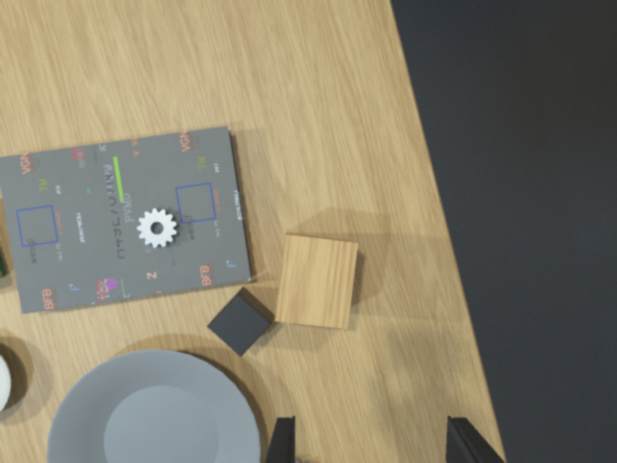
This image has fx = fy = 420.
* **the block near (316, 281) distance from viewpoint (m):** 0.339
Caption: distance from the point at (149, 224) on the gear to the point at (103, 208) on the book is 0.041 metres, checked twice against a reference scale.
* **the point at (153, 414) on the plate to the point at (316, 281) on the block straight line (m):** 0.187
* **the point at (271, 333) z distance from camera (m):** 0.363
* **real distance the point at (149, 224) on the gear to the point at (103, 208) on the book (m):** 0.041
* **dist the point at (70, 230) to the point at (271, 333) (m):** 0.182
